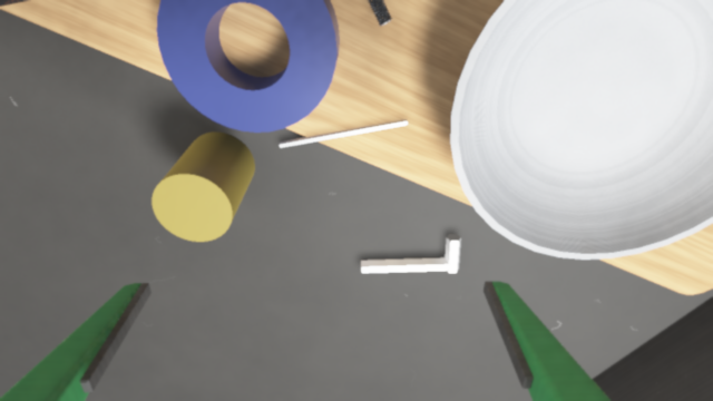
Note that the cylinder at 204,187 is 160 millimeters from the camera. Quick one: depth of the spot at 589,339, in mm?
249
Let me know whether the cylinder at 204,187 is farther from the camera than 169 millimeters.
no
